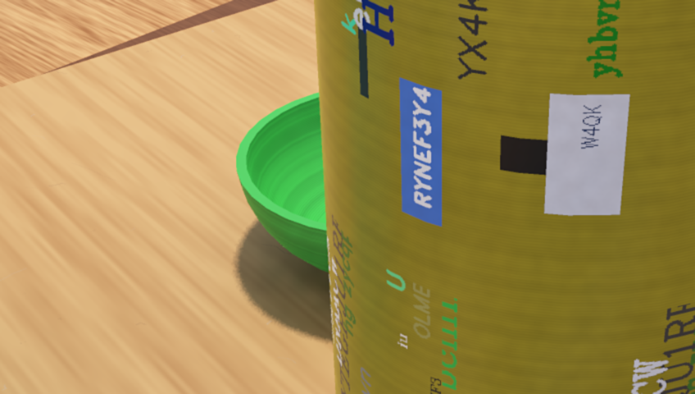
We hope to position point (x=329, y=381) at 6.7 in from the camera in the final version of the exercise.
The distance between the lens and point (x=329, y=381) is 13.8 in.
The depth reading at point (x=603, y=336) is 8.4 in.
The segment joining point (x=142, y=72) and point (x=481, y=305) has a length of 12.6 in.
